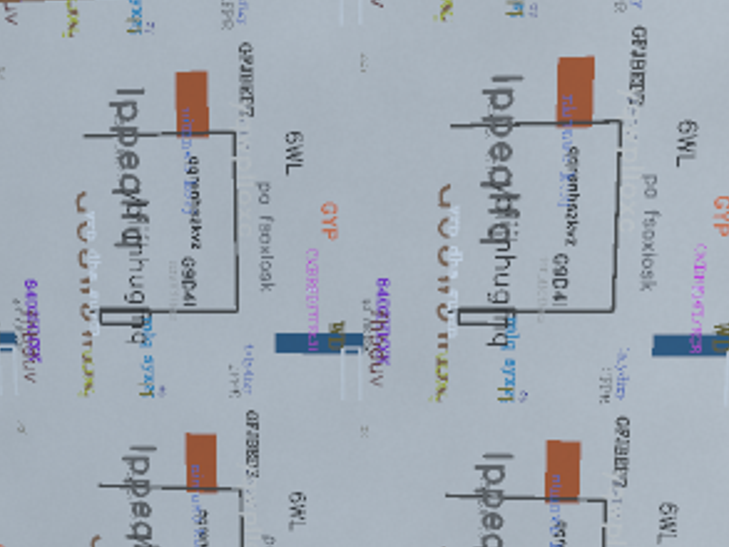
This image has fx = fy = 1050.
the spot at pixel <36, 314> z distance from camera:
19.3 centimetres
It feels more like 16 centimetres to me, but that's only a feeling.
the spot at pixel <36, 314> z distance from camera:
19.3 centimetres
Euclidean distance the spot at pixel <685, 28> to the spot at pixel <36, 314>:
12.3 centimetres
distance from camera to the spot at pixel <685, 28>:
18.3 centimetres
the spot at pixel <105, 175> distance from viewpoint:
19 centimetres
